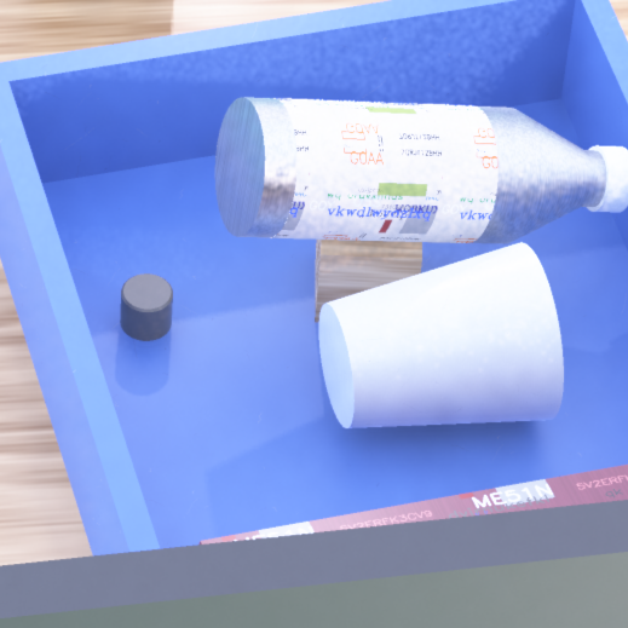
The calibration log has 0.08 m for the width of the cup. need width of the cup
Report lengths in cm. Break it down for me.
Actual size ≈ 8.0 cm (from the question)
Answer: 8.0 cm
